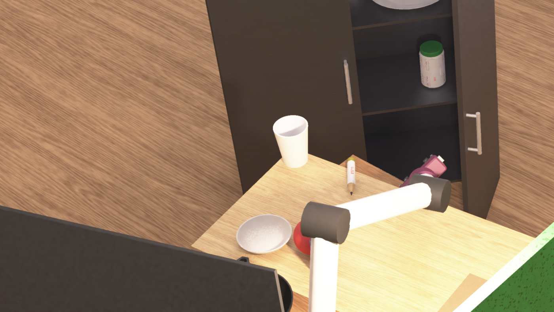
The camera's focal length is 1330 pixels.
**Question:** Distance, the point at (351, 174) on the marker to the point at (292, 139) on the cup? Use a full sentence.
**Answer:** The distance from the point at (351, 174) on the marker to the point at (292, 139) on the cup is 0.15 m.

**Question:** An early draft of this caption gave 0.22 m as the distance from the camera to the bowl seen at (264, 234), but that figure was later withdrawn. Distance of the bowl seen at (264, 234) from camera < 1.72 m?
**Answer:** No

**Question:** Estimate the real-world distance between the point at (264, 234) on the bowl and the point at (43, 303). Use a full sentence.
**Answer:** A string stretched from the point at (264, 234) on the bowl to the point at (43, 303) would measure 0.64 m.

